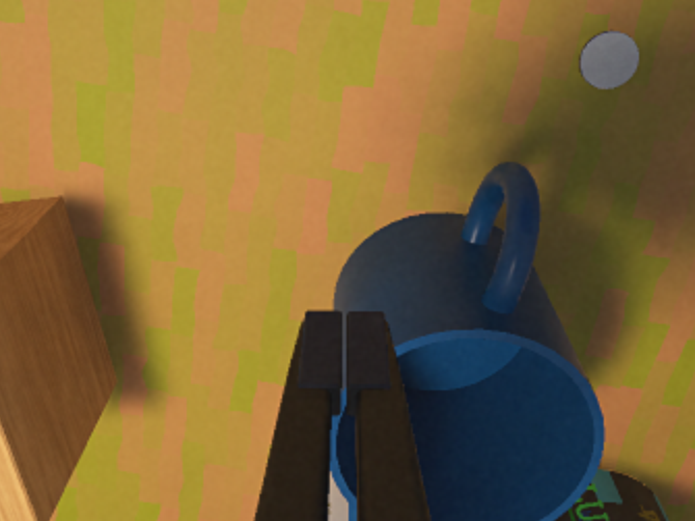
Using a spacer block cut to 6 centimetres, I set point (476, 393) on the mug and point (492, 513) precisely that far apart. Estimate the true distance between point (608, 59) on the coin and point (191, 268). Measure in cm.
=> 17.5
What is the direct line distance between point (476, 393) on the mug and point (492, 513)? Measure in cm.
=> 6
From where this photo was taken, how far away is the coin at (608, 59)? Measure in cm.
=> 24.2
